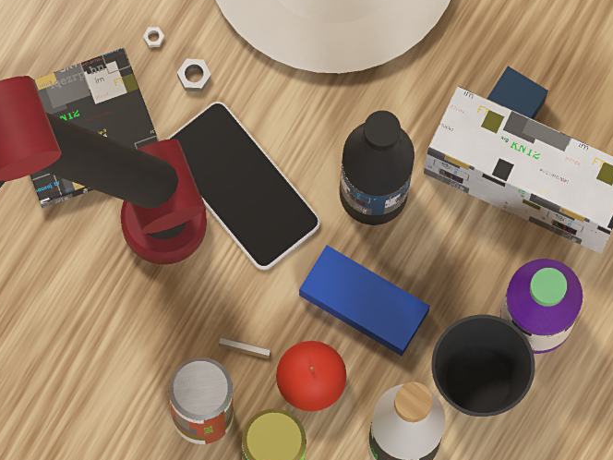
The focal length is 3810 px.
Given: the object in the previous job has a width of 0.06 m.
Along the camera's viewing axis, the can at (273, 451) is 3.14 m out.
